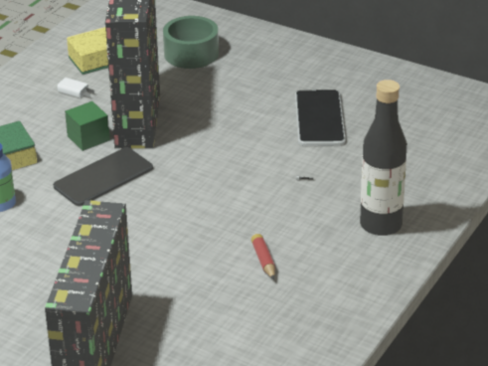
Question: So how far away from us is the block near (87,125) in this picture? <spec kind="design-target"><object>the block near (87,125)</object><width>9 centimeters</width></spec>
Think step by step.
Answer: Real size: about 6.9 cm
Opposite edges: (67, 133), (108, 118)
Size in the image = sqrt((108 - 67)^2 + (133 - 118)^2) = 44 px
Focal length: about 1470 px
Distance from the camera = focal length * real size / size in the image = 1470 * 6.9 / 44 = 230.5 cm
